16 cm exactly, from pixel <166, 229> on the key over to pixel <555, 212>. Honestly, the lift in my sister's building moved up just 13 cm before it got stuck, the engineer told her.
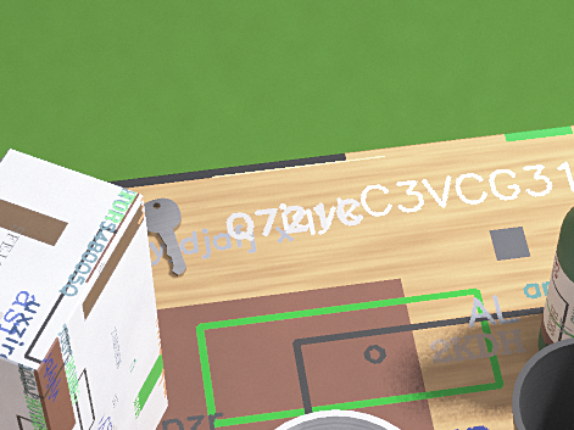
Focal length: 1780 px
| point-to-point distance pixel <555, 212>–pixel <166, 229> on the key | 16 cm |
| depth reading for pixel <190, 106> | 160 cm |
